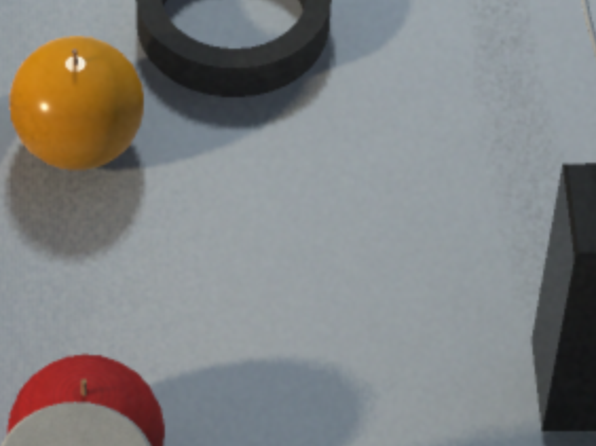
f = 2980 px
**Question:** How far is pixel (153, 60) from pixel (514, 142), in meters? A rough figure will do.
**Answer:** Estimated: 0.2 m.

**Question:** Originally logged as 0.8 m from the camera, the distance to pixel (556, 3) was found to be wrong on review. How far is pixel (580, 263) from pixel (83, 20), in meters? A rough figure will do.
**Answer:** Approximately 0.4 m.

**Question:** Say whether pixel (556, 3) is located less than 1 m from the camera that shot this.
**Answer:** no

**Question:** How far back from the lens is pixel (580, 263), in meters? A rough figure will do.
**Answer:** Maybe 1.3 m.

